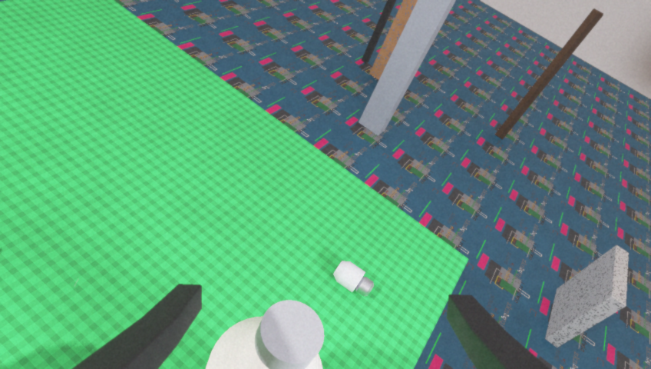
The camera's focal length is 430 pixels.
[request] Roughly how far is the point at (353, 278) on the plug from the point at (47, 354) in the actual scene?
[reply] 249 millimetres
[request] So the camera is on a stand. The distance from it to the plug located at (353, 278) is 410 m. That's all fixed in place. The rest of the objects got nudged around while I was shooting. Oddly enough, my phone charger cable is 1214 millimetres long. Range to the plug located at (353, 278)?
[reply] It looks closer to 409 millimetres, so I'd double-check that 410 m.
